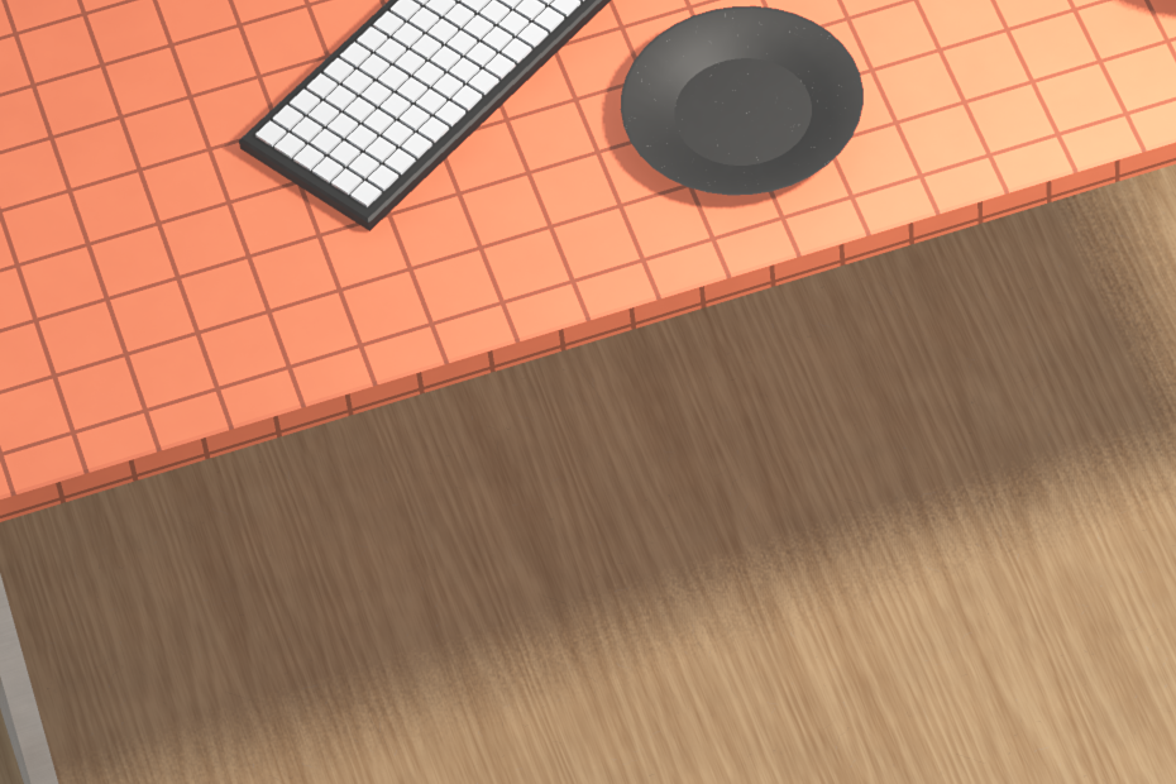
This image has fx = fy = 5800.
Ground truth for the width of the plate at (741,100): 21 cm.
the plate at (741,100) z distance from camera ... 505 cm
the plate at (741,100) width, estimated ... 21 cm
